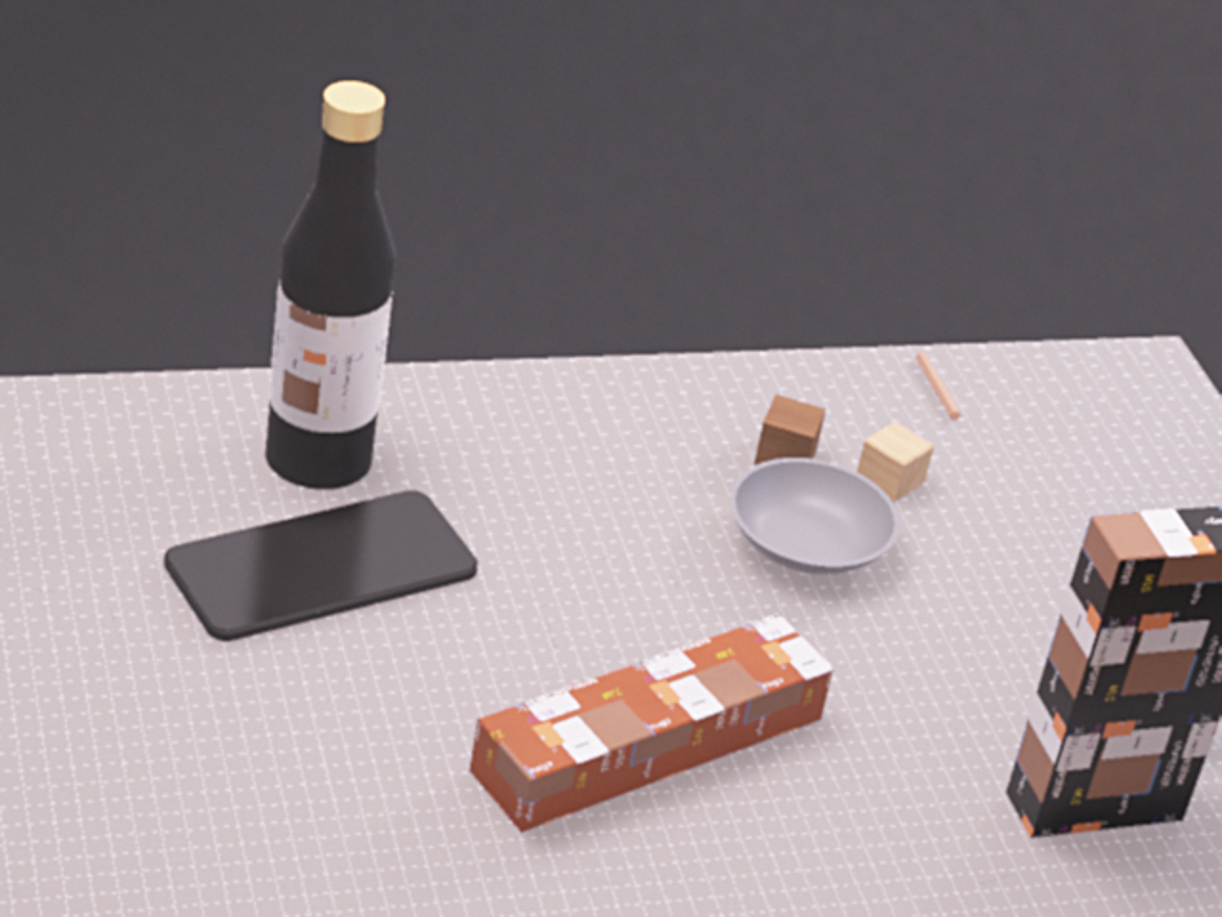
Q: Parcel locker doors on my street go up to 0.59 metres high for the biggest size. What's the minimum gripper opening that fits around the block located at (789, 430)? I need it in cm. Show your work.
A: Distance ≈ 161.6 cm
Edge pixels: (763, 429), (818, 443)
Size in the image = √((818 - 763)² + (443 - 429)²) = 57 px
Focal length ≈ 2850 px
True size = distance × size in the image / focal length = 161.6 × 57 / 2850 = 3.2 cm
